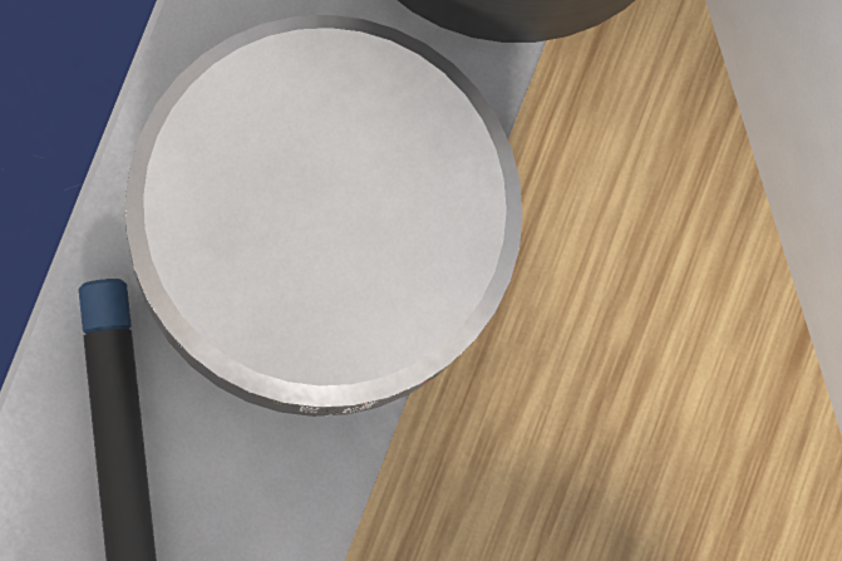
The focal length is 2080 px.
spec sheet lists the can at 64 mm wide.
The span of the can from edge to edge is 64 mm.
